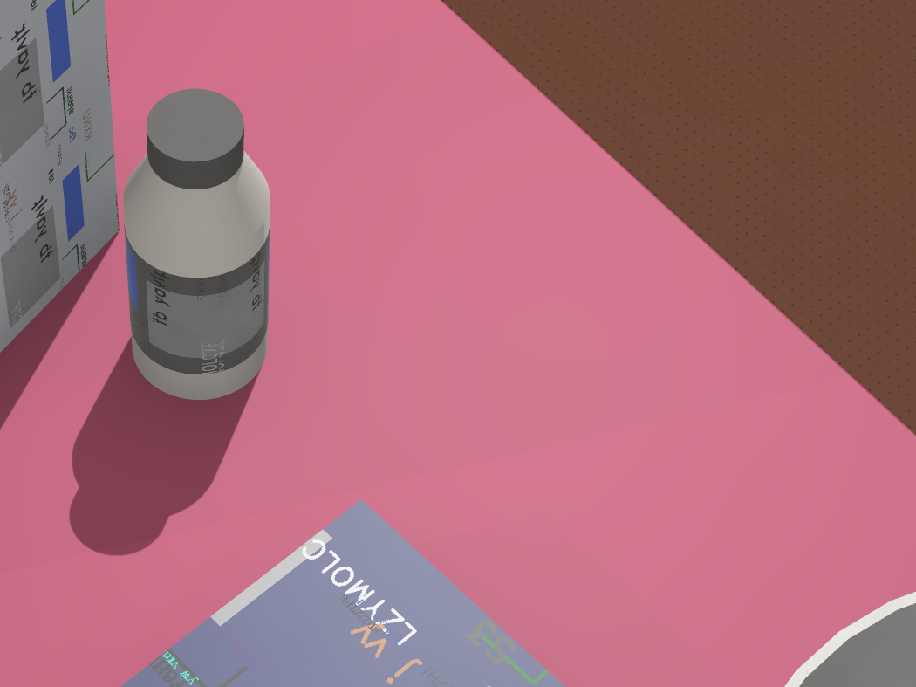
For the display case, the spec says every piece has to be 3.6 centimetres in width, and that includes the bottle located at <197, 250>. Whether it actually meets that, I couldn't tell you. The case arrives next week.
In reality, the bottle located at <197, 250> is 4.6 centimetres wide.
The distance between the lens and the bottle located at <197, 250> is 69.7 centimetres.
